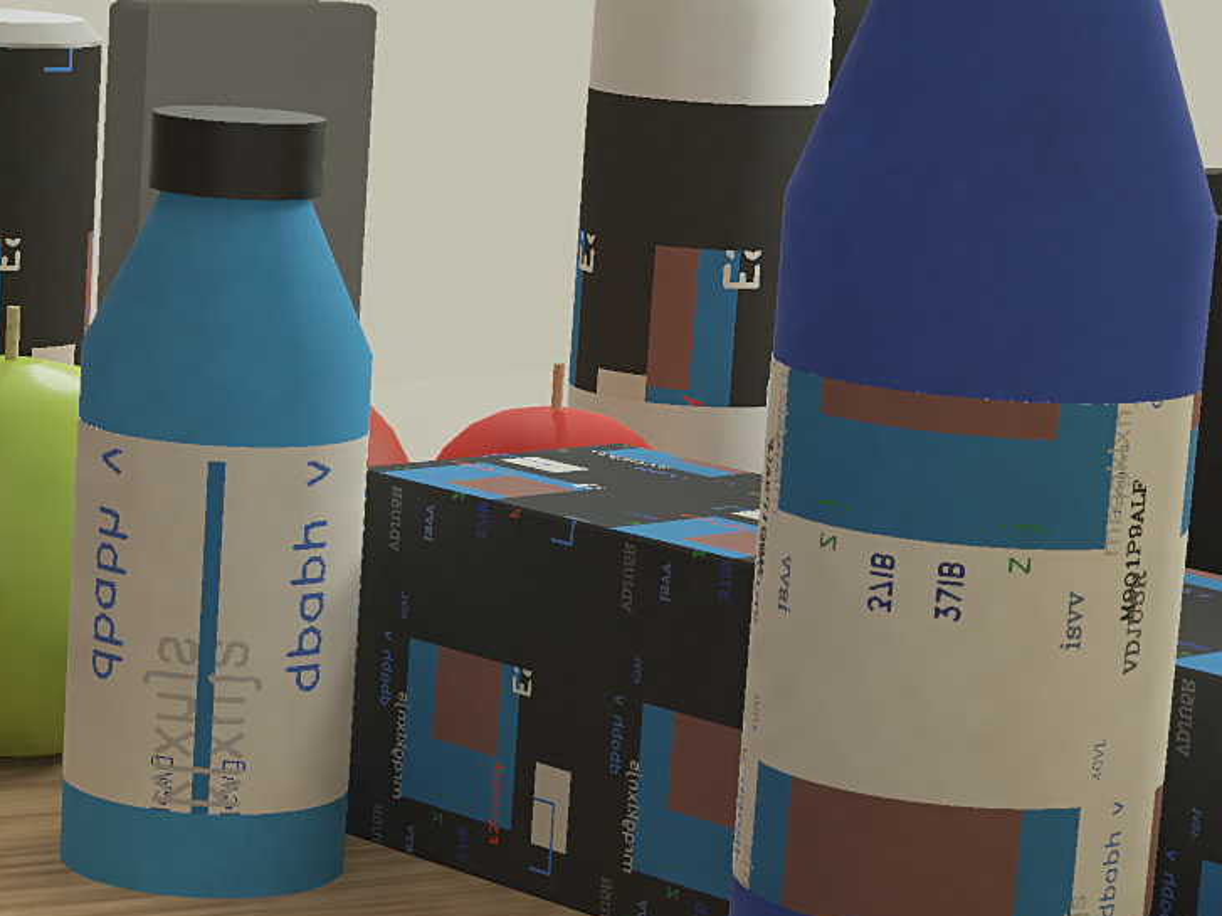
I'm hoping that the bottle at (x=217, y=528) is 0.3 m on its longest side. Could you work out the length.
0.13 m
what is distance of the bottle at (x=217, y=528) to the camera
0.72 m
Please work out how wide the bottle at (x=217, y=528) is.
0.05 m
